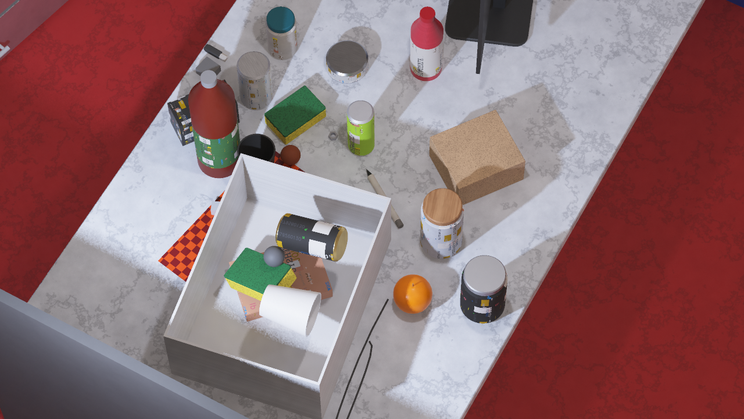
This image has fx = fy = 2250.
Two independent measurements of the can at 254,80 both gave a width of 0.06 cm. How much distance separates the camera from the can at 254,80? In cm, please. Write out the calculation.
0.06 cm can't be right, so I'll go by the picture.
Physical span ≈ 6.4 cm
Edges: (238, 82), (271, 78)
Span in pixels = √((271 − 238)² + (82 − 78)²) = 33 px
Distance = focal length × physical span ÷ span in pixels = 2250 × 6.4 ÷ 33 = 436.4 cm
